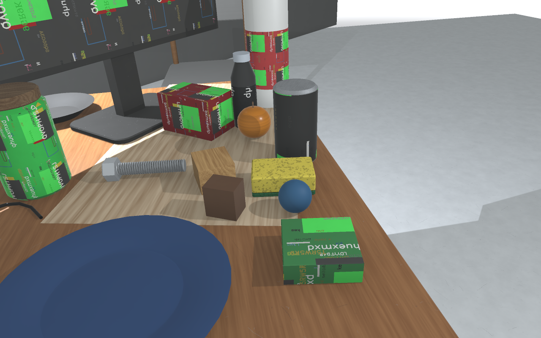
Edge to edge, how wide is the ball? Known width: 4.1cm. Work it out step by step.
Actual size = 4.1 cm, as given
Answer: 4.1 cm
